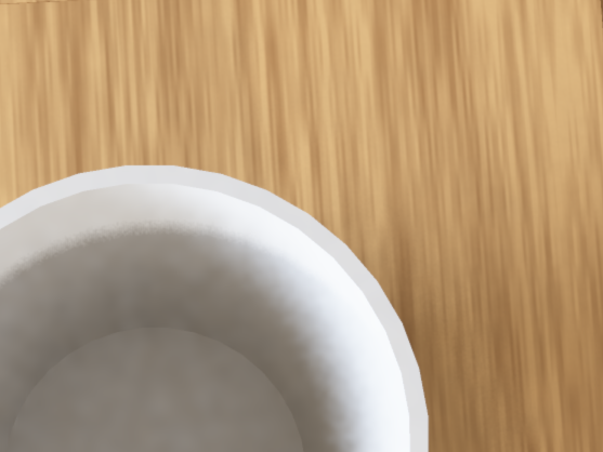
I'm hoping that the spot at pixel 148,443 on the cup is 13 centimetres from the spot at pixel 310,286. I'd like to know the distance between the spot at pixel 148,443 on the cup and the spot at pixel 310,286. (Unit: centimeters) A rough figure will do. roughly 7 centimetres
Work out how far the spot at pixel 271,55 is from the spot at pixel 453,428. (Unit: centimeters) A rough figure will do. roughly 8 centimetres
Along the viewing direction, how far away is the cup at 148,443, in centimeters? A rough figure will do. roughly 50 centimetres
